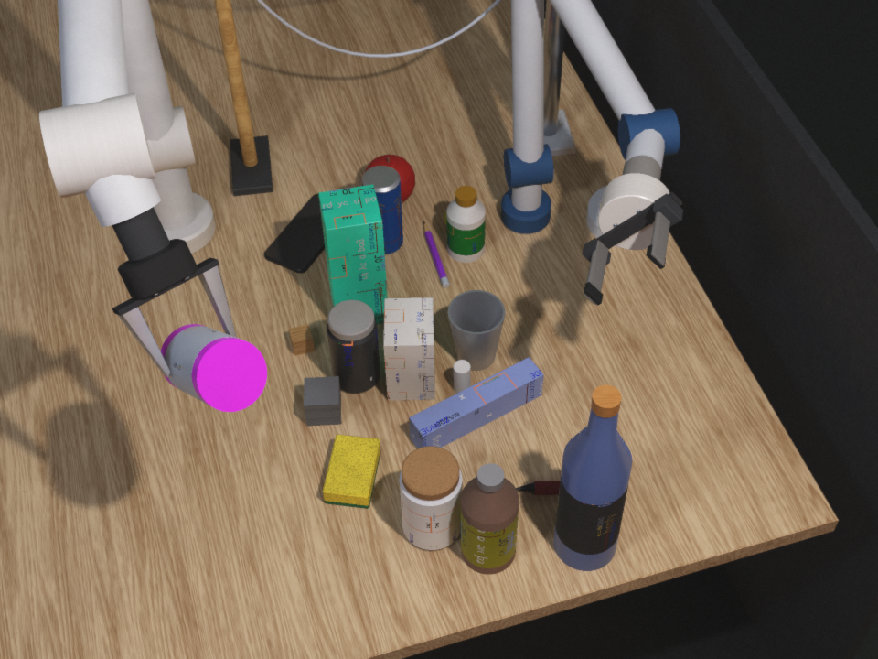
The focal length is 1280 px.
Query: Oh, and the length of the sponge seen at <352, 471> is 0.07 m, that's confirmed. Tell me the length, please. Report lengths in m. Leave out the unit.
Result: 0.07
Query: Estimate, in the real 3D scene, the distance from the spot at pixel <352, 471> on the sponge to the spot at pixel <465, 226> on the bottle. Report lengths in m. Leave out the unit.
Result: 0.31
